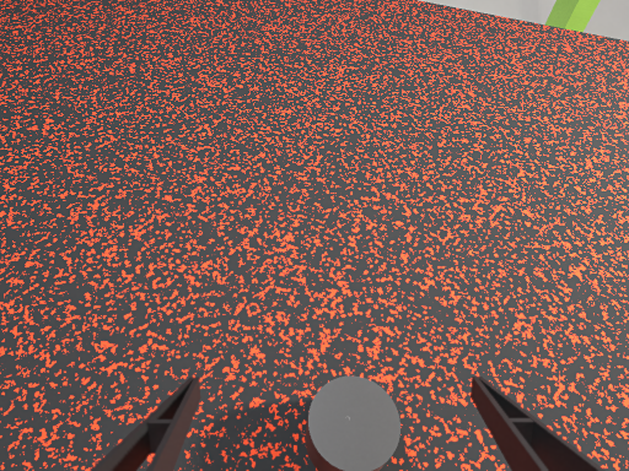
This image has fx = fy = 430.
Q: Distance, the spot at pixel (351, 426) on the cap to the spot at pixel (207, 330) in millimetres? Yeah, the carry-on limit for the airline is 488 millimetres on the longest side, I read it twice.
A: 105
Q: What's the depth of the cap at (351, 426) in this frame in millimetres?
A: 202
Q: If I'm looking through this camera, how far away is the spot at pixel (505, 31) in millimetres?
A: 545
